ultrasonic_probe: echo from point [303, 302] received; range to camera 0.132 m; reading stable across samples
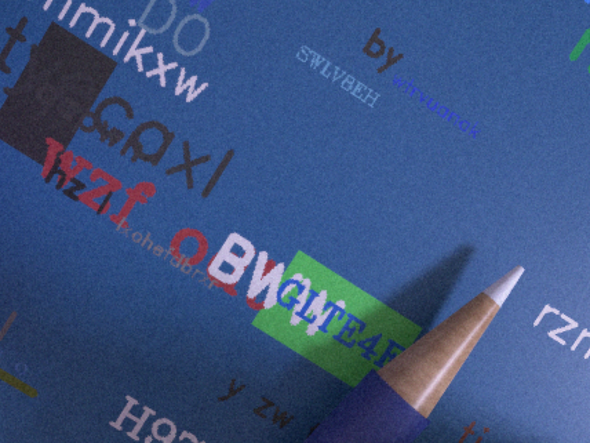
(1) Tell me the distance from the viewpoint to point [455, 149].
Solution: Depth: 0.134 m.
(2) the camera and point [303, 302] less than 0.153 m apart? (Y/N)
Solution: Y
